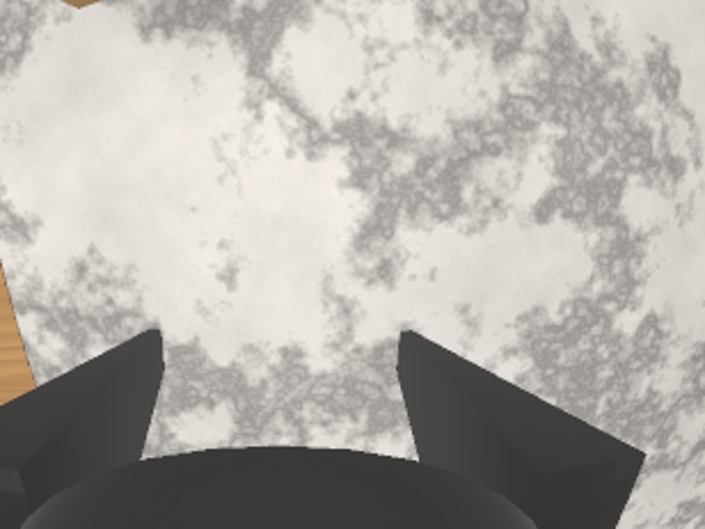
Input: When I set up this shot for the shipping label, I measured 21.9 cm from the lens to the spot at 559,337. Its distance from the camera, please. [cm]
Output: 21.9 cm
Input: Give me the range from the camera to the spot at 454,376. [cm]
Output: 9.6 cm
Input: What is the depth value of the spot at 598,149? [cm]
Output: 19.7 cm
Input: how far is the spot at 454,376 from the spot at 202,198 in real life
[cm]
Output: 12.4 cm
